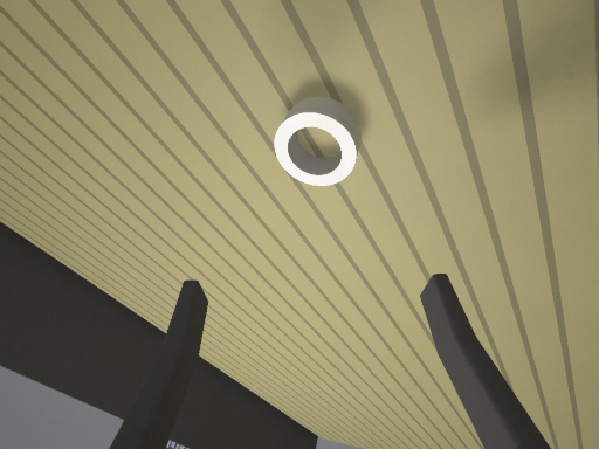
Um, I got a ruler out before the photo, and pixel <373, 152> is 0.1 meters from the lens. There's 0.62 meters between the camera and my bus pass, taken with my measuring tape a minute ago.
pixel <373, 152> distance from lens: 0.1 meters
